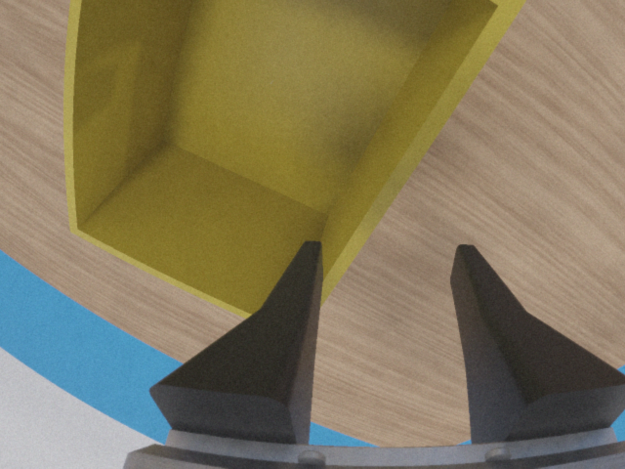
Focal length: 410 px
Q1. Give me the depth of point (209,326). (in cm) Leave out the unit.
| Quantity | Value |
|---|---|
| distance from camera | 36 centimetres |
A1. 36

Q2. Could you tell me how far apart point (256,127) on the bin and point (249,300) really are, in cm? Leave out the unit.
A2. 9.2

